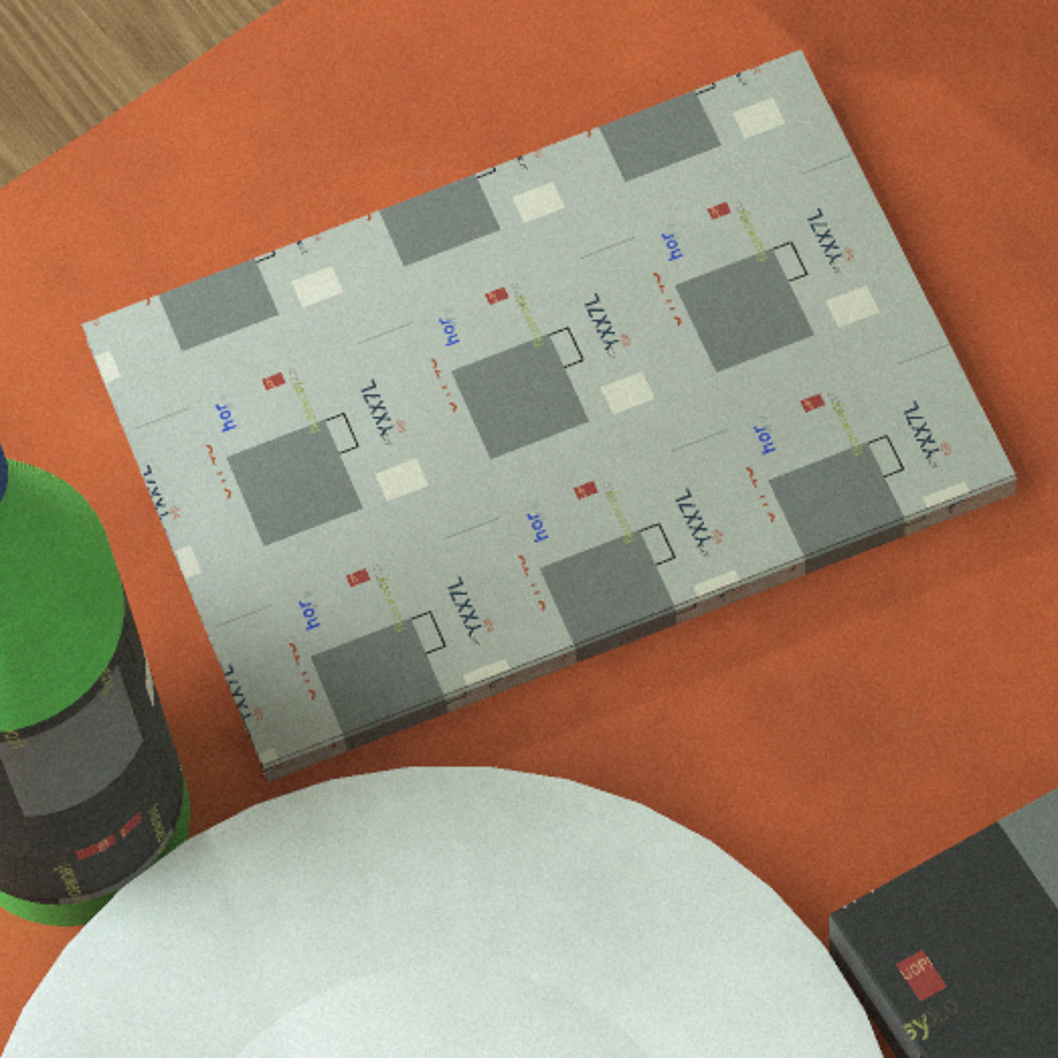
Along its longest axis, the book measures 8.5 inches.
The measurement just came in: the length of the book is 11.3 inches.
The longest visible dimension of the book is 11.3 inches.
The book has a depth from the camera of 62.2 inches.
